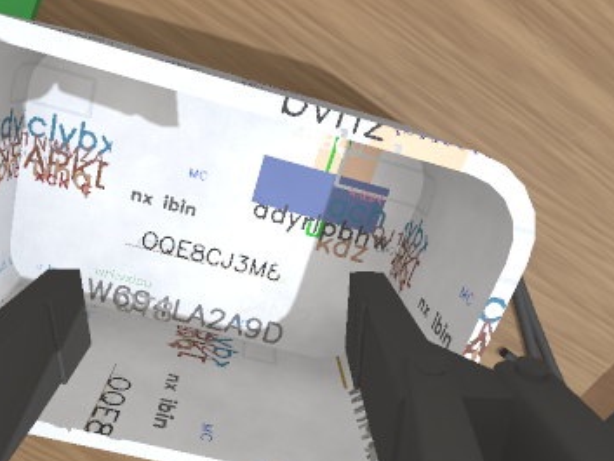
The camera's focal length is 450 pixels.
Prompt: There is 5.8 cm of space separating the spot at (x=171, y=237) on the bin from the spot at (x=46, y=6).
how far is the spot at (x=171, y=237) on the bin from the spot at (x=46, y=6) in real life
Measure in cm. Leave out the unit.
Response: 5.8

